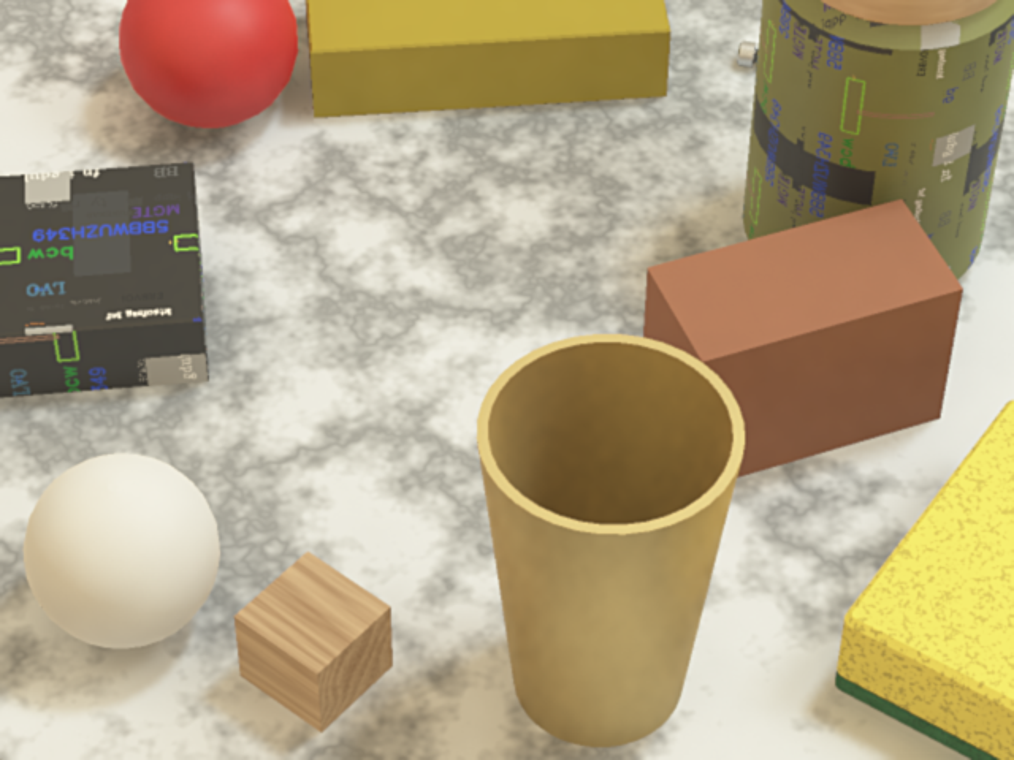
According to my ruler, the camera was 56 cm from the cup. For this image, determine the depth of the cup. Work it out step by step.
Distance ~ 56.0 cm, as given
There's nothing to calculate: the depth is 56.0 cm.
